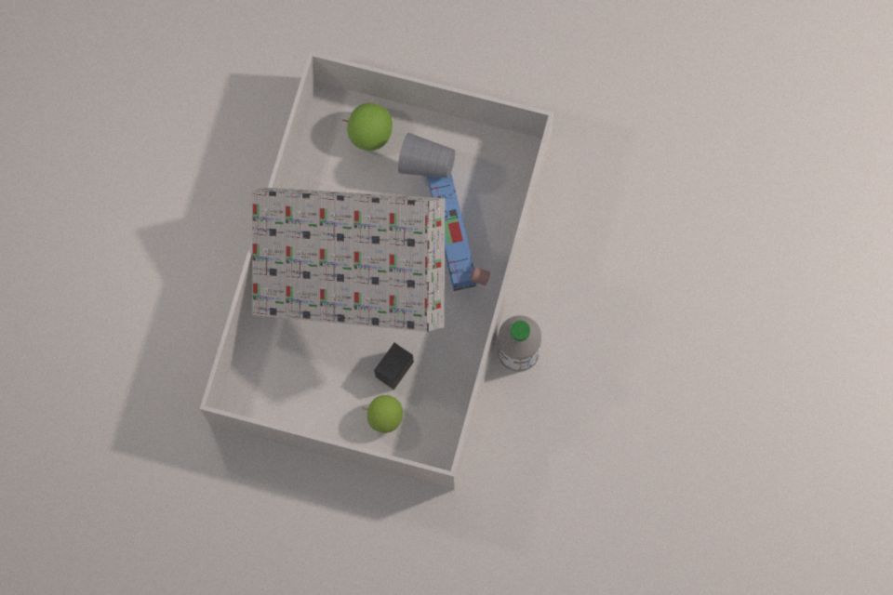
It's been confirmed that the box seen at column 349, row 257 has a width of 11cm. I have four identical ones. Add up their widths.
44cm
